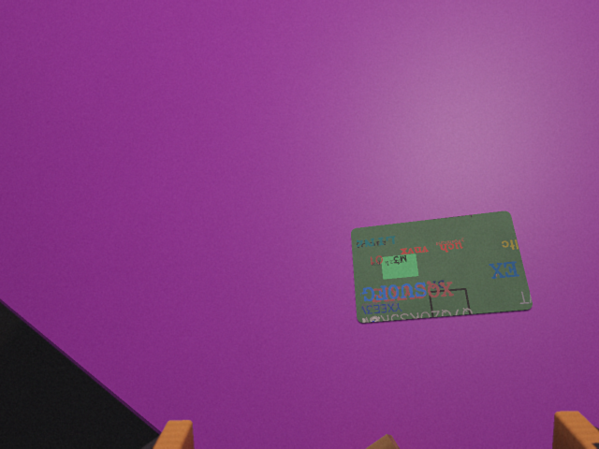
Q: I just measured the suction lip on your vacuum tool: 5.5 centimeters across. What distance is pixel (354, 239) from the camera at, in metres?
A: about 0.256m
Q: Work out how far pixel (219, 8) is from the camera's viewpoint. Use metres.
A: about 0.37m
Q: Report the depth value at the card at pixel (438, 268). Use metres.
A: about 0.237m
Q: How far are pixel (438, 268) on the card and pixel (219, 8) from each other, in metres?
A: about 0.274m
